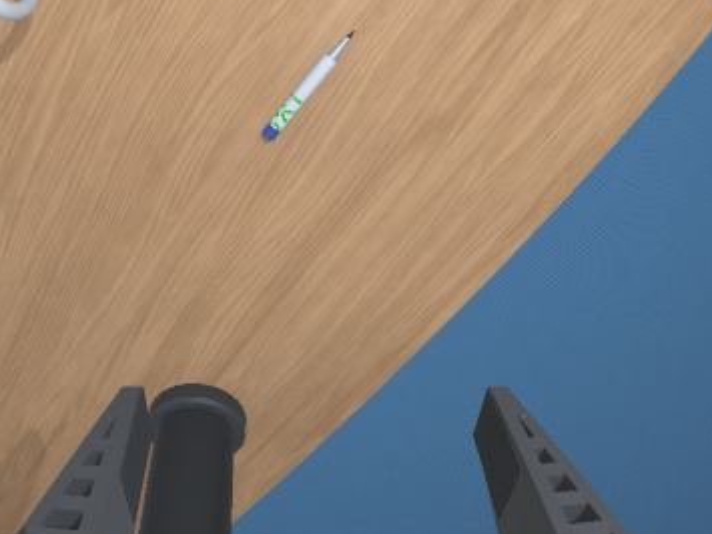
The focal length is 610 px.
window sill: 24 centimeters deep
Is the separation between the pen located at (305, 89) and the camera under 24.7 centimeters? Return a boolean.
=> False
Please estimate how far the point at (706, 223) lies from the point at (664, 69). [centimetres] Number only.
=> 133.4
